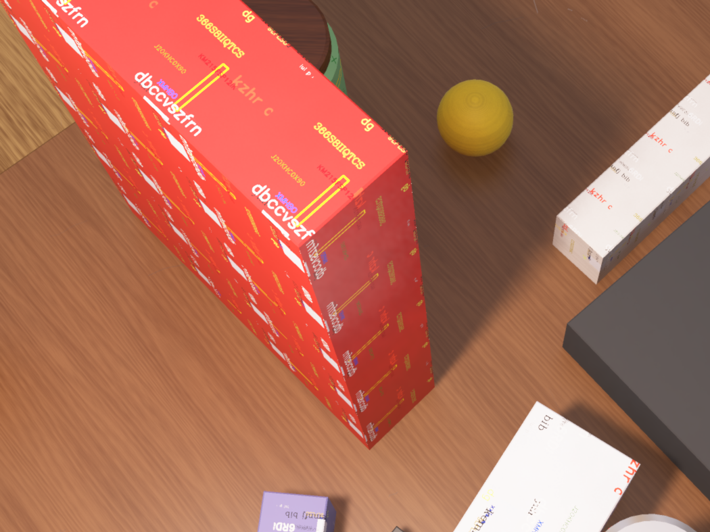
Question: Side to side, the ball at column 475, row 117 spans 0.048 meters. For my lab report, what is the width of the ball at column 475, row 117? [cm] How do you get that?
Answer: Real size ~ 4.8 cm (as stated)
Answer: 4.8 cm
